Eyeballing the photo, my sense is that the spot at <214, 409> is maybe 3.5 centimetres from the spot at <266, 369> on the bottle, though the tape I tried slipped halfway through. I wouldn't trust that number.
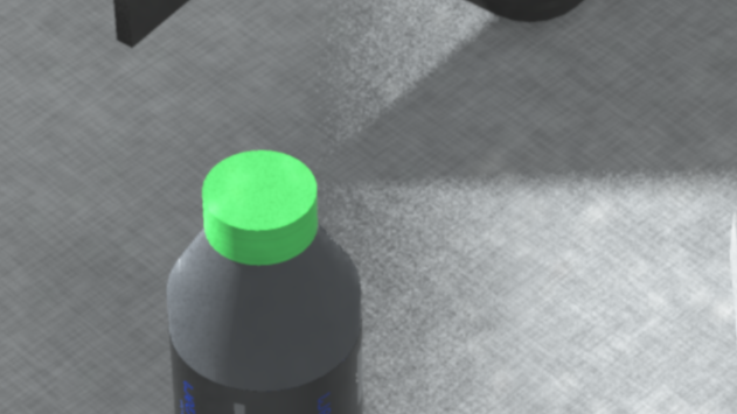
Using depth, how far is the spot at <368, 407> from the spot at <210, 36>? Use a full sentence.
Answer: A straight line from the spot at <368, 407> to the spot at <210, 36> would be 22.3 centimetres long.
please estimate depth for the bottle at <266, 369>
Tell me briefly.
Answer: The camera depth at the bottle at <266, 369> is 95.5 centimetres.
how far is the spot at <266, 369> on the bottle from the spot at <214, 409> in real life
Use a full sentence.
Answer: The 3D distance between the spot at <266, 369> on the bottle and the spot at <214, 409> comes to 2.5 centimetres.
